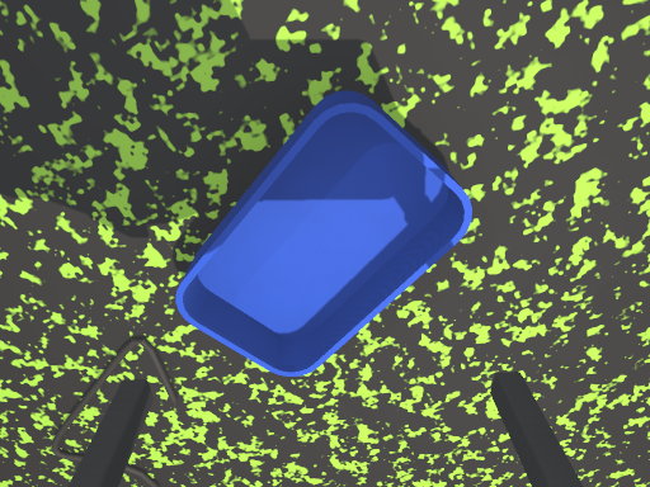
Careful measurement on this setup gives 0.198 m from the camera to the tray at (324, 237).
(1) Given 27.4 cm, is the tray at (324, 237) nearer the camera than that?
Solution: Yes
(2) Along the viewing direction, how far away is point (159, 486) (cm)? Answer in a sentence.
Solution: That's 28.8 cm.
